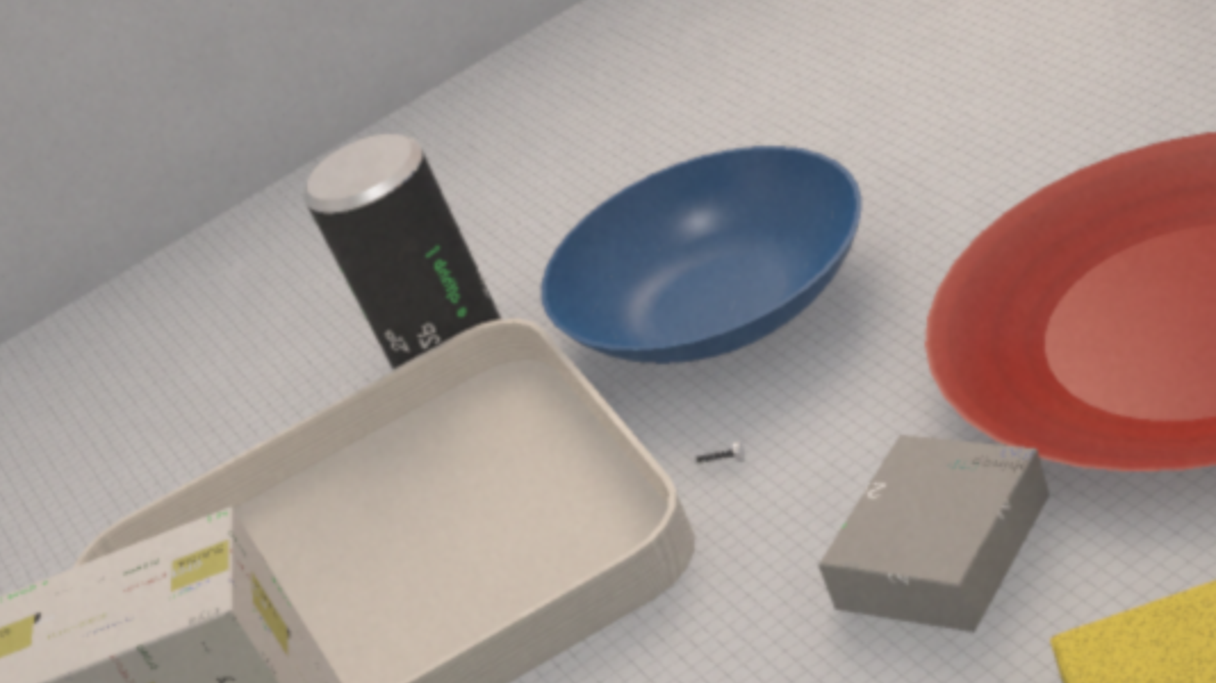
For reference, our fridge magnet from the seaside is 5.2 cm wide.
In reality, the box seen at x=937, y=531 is 7 cm wide.
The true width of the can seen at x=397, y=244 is 6.5 cm.
